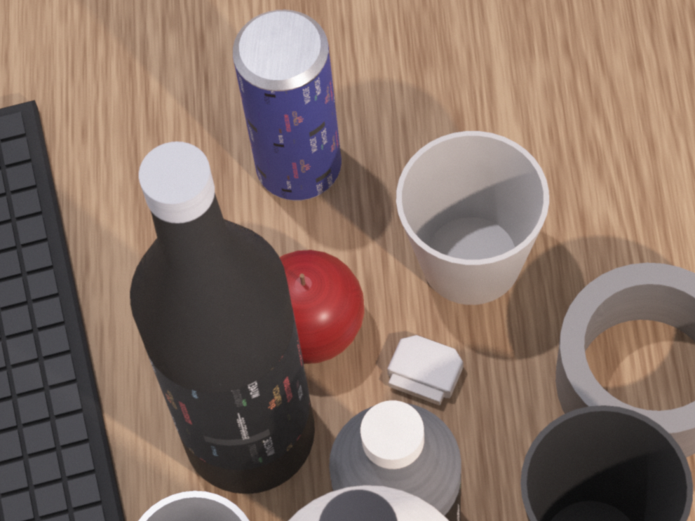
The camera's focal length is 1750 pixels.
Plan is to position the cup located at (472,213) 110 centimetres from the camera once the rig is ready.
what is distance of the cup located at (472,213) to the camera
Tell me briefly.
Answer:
Roughly 105.1 centimetres.
